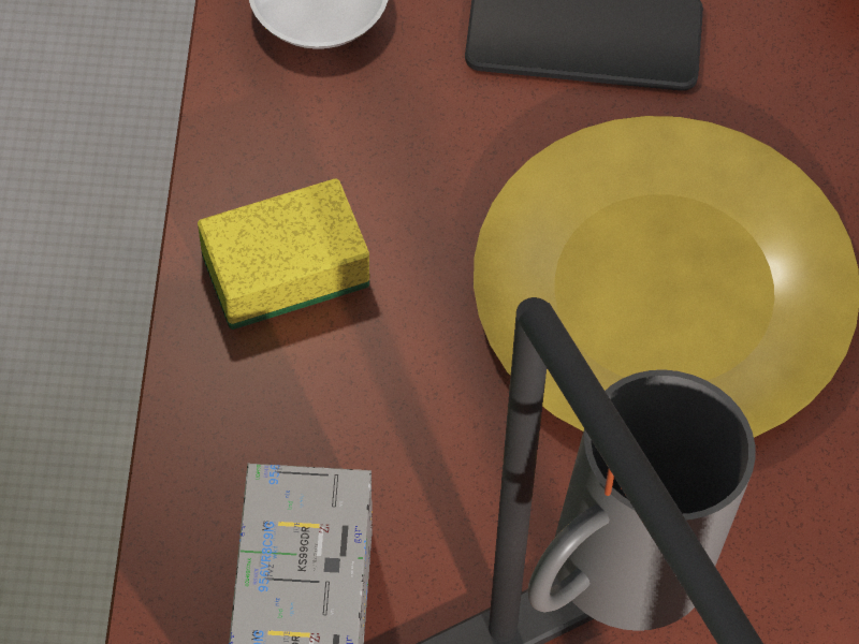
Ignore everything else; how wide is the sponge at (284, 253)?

Approx. 0.09 metres

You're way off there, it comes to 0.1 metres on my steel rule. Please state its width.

0.1 metres

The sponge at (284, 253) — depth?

Approx. 1.62 metres

